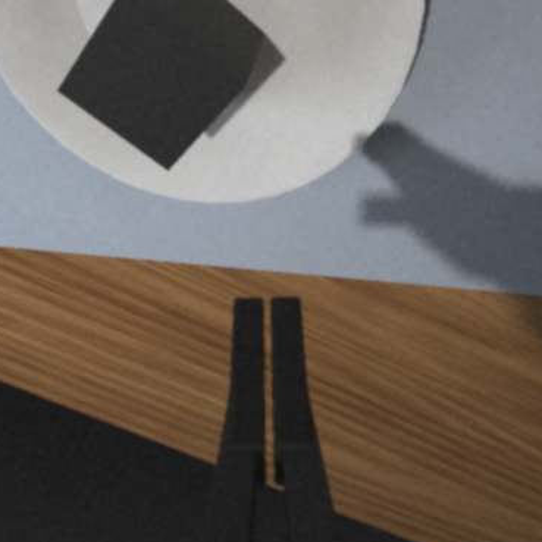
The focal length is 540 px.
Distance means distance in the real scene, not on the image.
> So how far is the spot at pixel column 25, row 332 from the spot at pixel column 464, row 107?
~0.357 m
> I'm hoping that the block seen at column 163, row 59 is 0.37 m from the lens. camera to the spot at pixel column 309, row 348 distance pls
Its depth is about 0.398 m.
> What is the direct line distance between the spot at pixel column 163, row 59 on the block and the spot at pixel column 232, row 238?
Around 0.15 m.
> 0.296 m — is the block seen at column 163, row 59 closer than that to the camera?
yes
